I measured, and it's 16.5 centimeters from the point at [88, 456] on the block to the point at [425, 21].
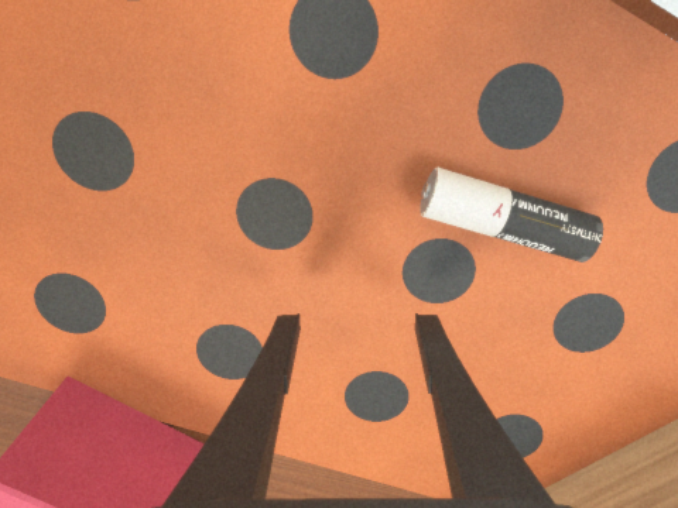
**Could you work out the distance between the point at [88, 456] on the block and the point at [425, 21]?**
16.5 centimeters

